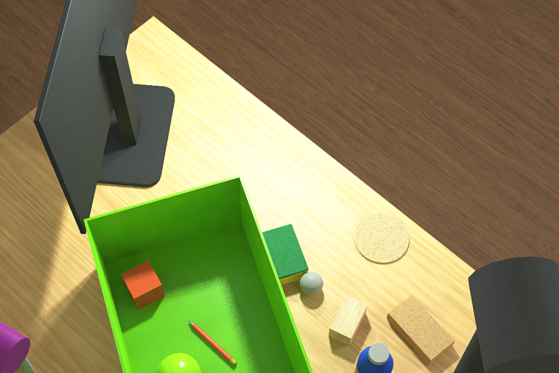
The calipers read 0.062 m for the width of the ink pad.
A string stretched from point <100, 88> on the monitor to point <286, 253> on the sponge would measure 0.4 m.
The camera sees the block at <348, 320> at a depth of 1.5 m.
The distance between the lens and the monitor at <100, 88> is 1.5 m.
